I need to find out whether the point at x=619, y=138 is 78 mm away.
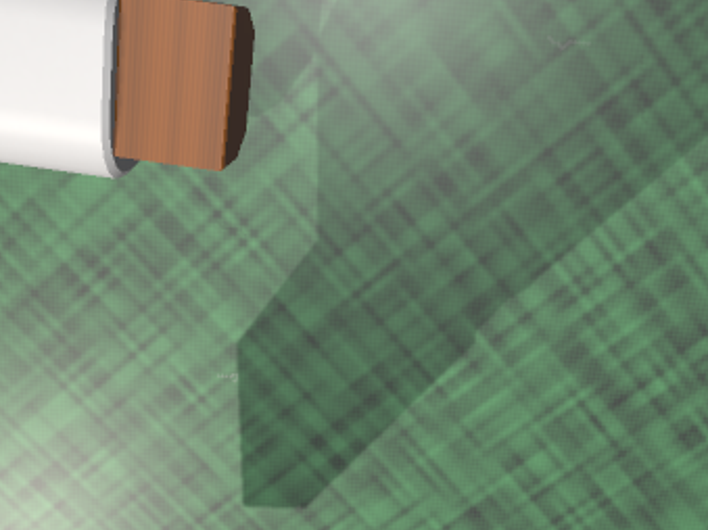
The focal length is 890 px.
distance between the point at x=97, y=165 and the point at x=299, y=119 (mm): 23
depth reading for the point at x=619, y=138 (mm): 97
